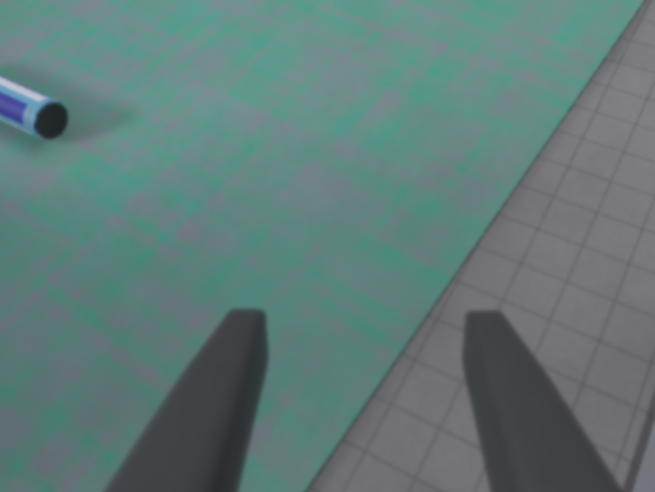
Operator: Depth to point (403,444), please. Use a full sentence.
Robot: Point (403,444) sits 12.5 cm from the camera.
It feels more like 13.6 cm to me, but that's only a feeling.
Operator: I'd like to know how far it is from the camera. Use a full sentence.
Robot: The scene depth at point (403,444) is 12.5 cm.
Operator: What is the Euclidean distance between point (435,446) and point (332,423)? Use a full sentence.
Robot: A straight line from point (435,446) to point (332,423) would be 2 cm long.
